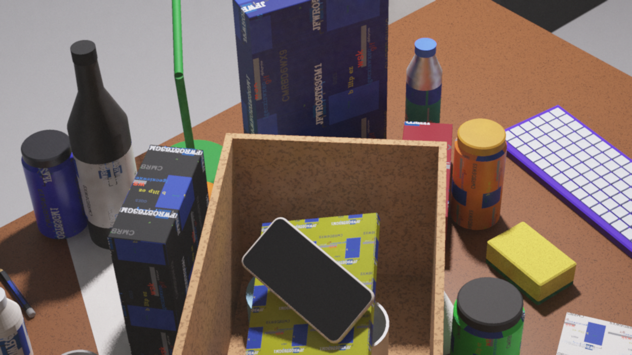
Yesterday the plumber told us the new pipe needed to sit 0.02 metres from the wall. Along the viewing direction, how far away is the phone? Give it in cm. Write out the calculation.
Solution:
True size ≈ 14.7 cm
Edge pixels: (258, 239), (357, 321)
Size in the image = √((357 - 258)² + (321 - 239)²) = 129 px
Focal length ≈ 1170 px
Depth = focal length × true size / size in the image = 1170 × 14.7 / 129 = 133.3 cm
